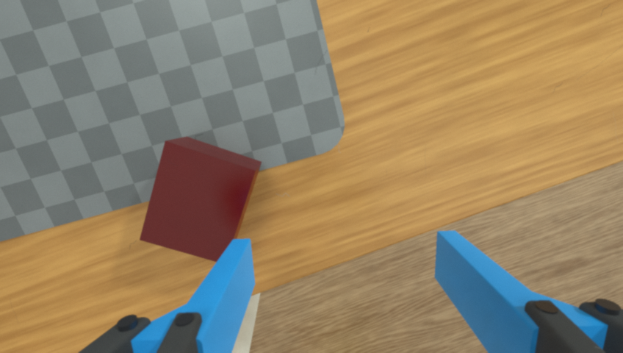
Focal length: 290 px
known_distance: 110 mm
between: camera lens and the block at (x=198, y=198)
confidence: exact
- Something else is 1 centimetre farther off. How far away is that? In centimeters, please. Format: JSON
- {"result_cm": 12}
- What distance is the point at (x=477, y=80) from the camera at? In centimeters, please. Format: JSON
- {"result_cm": 12.9}
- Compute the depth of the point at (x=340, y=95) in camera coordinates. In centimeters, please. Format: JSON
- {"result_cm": 12.7}
